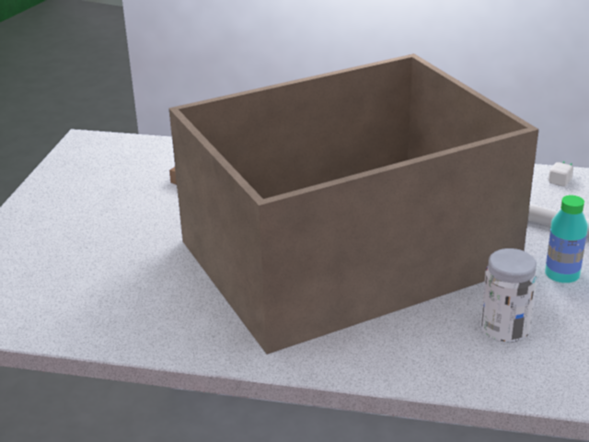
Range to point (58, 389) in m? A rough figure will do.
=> 2.57 metres
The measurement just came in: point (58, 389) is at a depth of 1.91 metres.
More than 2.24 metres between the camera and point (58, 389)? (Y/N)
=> N
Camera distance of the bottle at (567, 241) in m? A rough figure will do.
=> 0.97 metres
